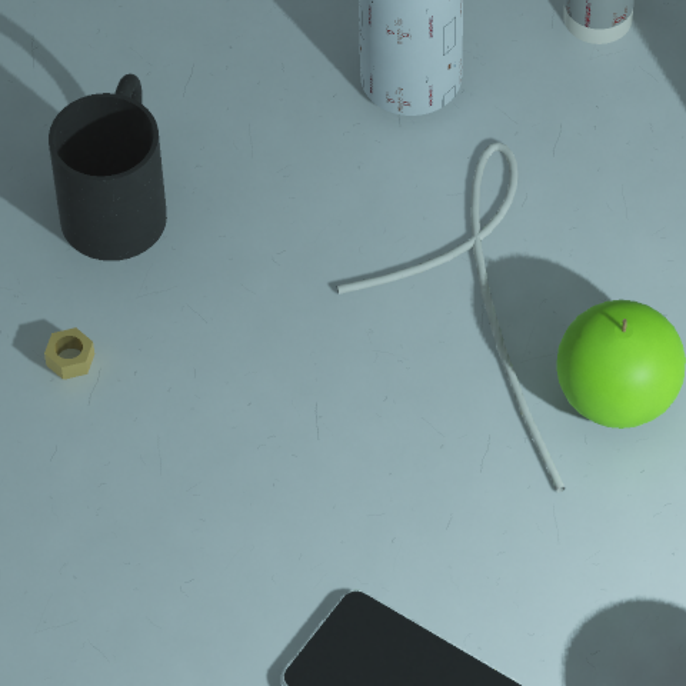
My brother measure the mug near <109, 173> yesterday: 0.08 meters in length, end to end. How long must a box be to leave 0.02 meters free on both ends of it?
0.12 meters

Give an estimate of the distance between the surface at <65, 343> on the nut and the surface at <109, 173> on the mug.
About 0.1 meters

